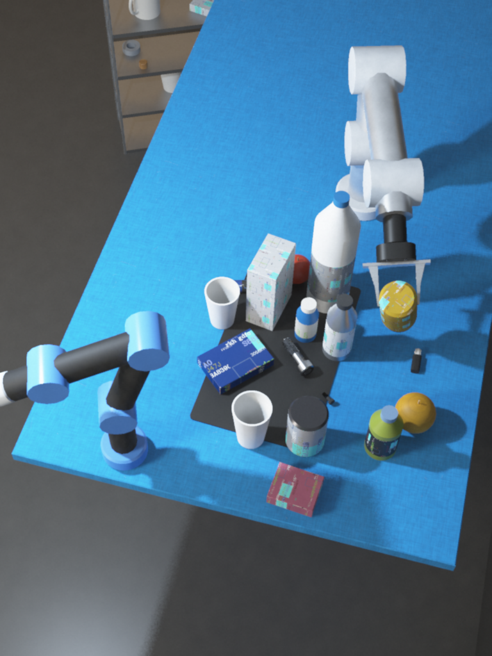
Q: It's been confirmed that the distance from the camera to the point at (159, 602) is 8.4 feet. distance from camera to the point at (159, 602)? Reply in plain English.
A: The point at (159, 602) sits 8.4 feet from the camera.
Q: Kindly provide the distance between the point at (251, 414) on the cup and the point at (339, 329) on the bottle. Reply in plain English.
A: The straight-line distance between the point at (251, 414) on the cup and the point at (339, 329) on the bottle is 0.8 feet.
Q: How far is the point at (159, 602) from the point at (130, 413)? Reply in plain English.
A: Measured in 3D, the distance from the point at (159, 602) to the point at (130, 413) is 3.5 feet.
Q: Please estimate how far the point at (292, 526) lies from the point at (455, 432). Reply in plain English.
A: Measured in 3D, the distance from the point at (292, 526) to the point at (455, 432) is 1.2 feet.
